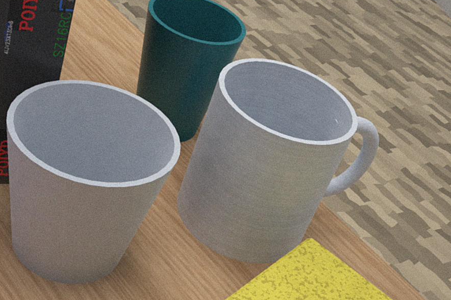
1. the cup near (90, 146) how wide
7.5 cm
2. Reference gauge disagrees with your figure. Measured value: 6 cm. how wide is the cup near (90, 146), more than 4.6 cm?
yes
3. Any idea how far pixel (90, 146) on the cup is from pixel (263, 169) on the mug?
7.7 cm
